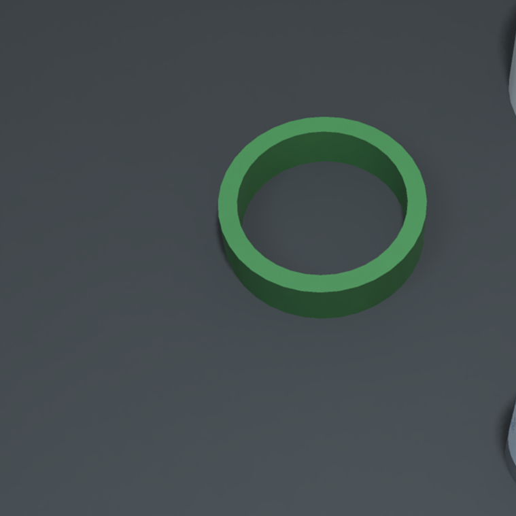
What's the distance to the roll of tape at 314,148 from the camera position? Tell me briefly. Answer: 23.8 inches, roughly.
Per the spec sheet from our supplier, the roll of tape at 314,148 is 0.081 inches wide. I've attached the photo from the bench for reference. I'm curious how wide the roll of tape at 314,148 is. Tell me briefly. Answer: About 3.6 inches, going by the photo. Is 0.081 inches a typo?
